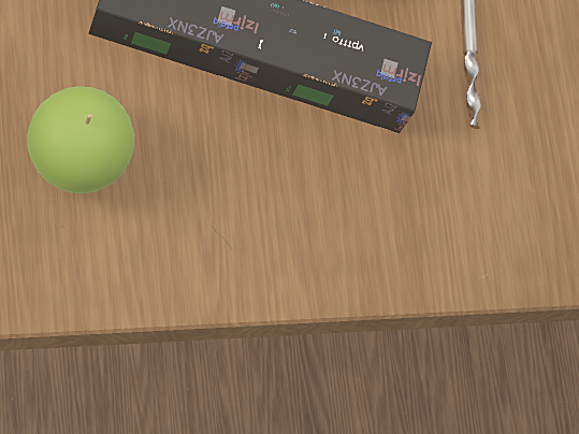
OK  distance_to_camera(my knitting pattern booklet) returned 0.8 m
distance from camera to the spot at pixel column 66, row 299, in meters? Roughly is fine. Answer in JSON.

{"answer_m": 1.3}

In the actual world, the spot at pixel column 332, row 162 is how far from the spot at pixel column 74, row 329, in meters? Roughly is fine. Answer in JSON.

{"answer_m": 0.2}

